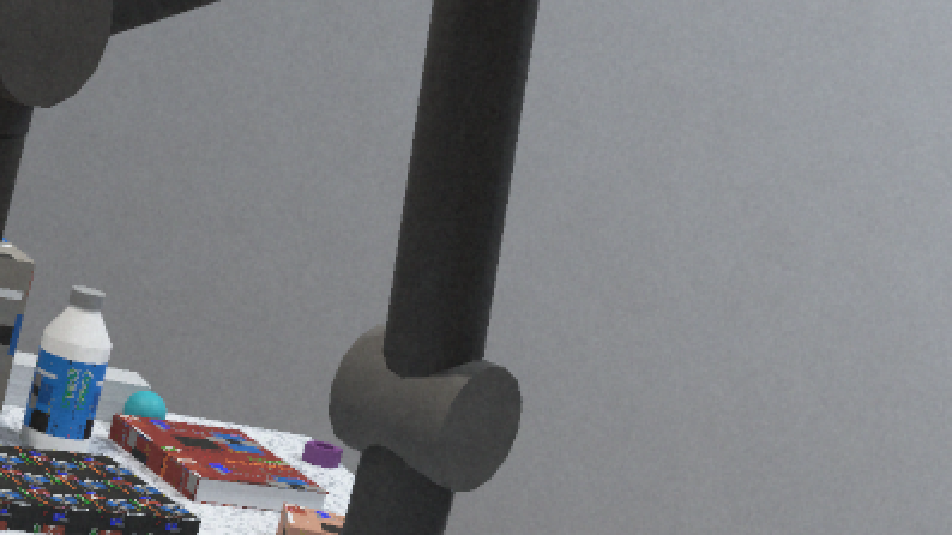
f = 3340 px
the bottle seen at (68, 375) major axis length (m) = 0.14
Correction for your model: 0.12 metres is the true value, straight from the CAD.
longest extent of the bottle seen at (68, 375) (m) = 0.12
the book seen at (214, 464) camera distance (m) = 2.46
